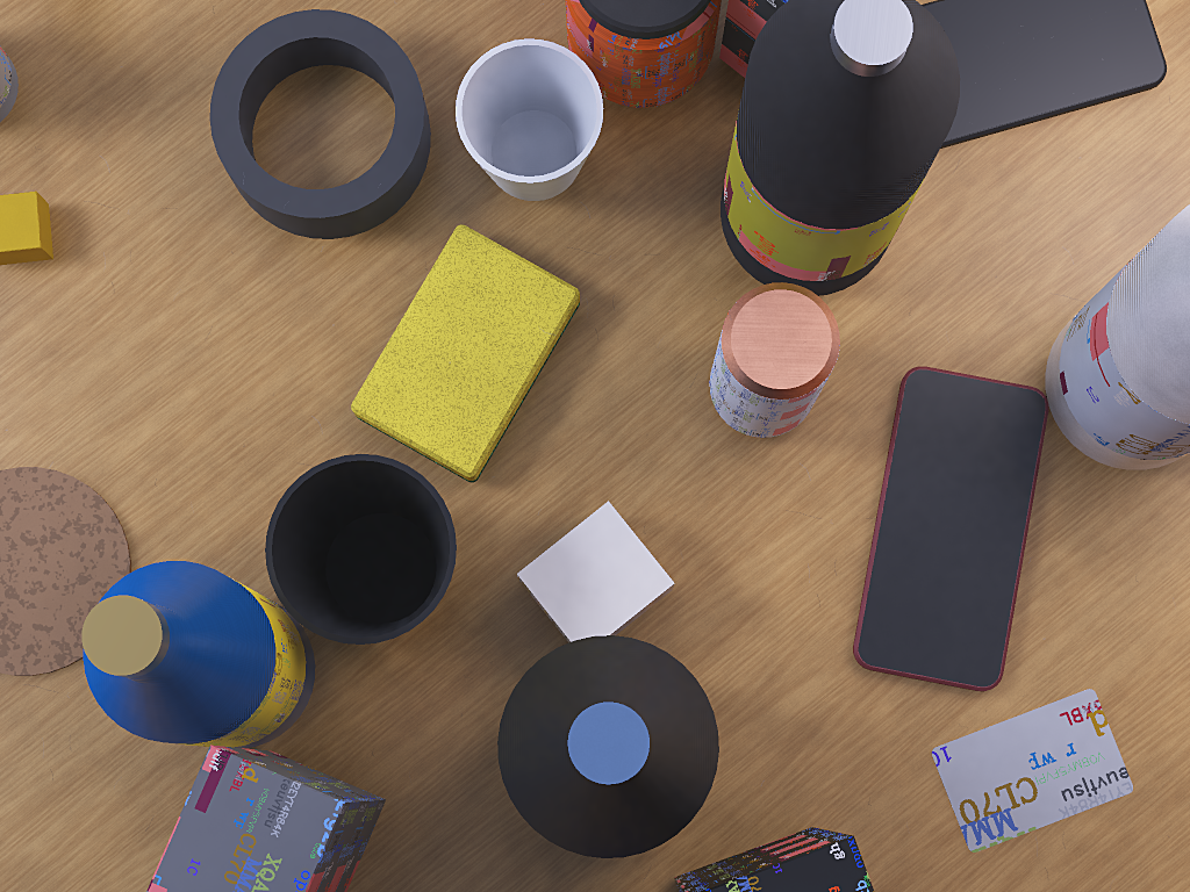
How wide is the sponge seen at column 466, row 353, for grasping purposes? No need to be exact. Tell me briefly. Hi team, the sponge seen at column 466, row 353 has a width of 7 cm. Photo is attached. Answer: 7 cm wide.
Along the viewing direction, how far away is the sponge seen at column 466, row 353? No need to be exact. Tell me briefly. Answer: 121 cm from the camera.
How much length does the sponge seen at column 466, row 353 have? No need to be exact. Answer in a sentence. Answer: It's 11 cm long.
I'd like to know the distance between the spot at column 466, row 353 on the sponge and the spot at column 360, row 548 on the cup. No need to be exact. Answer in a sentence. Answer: It comes to 11 cm.
